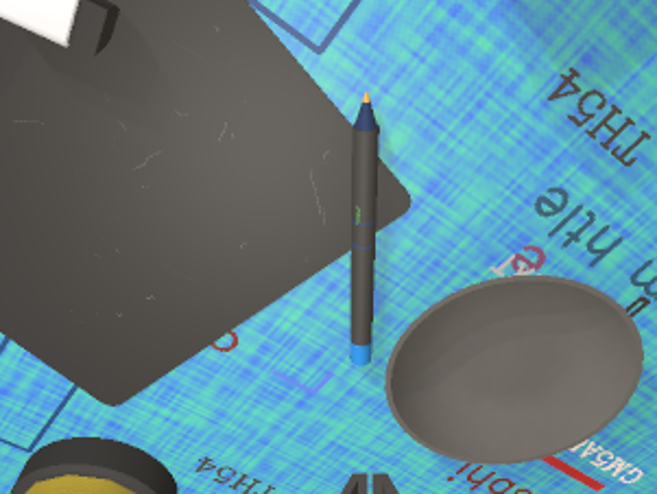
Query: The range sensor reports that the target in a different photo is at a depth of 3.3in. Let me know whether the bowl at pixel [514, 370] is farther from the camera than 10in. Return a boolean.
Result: True
